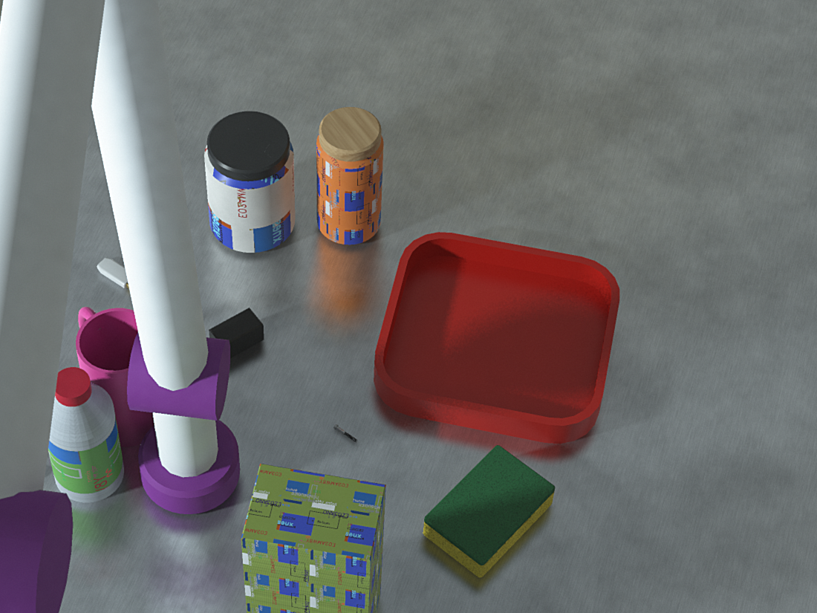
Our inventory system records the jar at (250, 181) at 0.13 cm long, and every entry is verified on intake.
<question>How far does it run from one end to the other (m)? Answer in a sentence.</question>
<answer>0.13 cm can't be right. It looks like about 0.13 meters.</answer>
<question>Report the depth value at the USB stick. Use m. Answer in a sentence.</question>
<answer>That's 1.72 meters.</answer>
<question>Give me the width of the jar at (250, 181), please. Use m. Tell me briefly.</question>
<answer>Approximately 0.08 meters.</answer>
